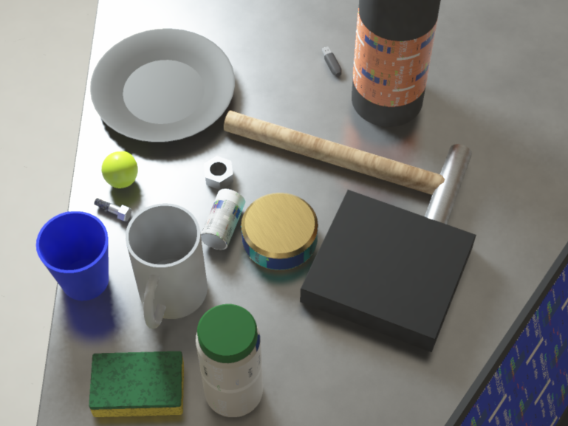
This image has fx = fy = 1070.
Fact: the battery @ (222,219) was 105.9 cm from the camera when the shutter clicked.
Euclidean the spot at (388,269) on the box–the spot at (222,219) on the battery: 17 cm
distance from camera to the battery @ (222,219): 105.9 cm
